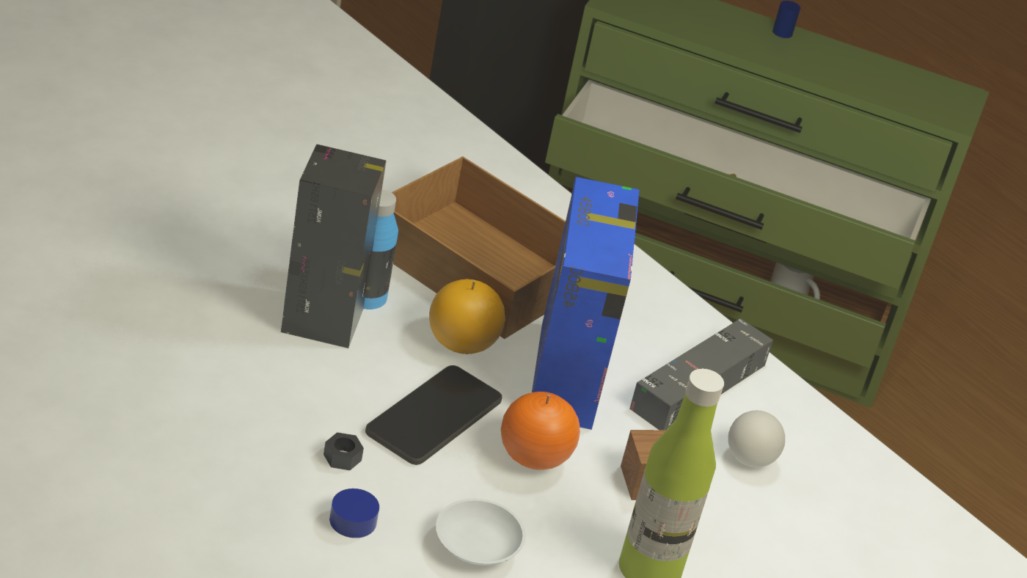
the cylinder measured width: 0.04 meters
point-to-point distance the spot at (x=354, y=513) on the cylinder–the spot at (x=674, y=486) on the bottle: 0.29 meters
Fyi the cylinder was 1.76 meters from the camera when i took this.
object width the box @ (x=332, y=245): 0.08 meters
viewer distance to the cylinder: 1.76 meters
